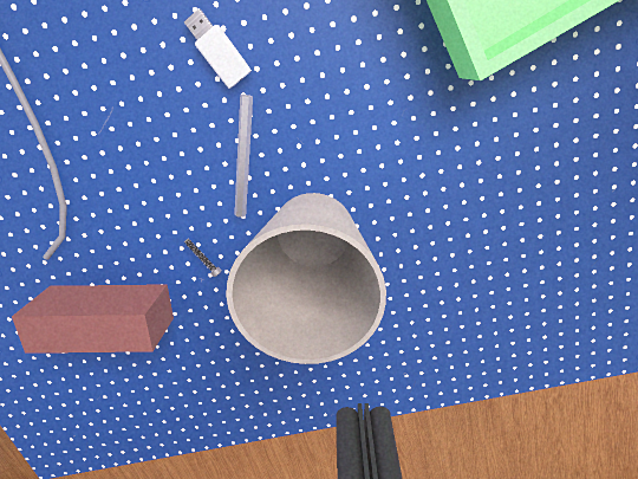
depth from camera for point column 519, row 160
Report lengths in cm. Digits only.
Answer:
29
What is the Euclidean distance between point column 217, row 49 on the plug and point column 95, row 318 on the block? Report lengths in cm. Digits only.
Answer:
19.2
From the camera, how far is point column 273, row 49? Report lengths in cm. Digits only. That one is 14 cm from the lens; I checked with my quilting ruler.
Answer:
14
